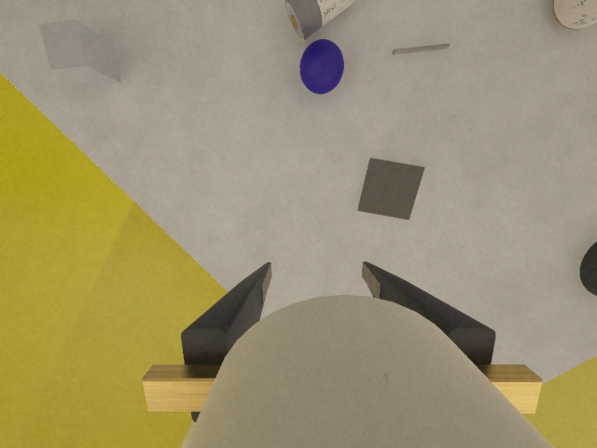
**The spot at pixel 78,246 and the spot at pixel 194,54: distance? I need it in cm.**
144.1 cm

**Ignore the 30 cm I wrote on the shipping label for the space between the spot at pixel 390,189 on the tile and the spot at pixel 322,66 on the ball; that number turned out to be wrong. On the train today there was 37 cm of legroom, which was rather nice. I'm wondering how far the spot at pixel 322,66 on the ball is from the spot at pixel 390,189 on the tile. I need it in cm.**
14.2 cm

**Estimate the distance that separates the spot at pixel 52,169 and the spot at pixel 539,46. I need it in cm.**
169.5 cm

